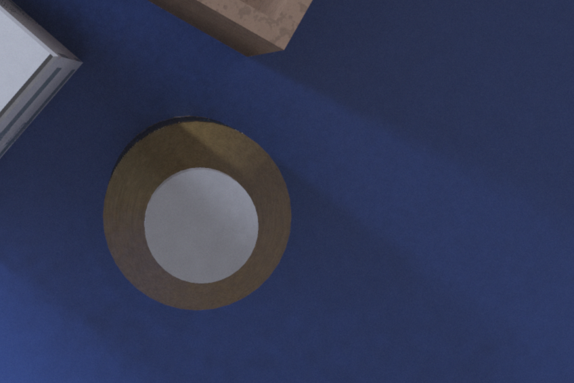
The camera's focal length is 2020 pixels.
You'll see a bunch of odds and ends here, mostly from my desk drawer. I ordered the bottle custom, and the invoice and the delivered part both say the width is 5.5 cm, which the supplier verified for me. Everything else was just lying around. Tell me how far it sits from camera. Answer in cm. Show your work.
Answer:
Real size ≈ 5.5 cm, as given
Edges: (111, 175), (282, 254)
Size in the image = √((282 − 111)² + (254 − 175)²) = 188 px
Distance = focal length × real size / size in the image = 2020 × 5.5 / 188 = 59.1 cm
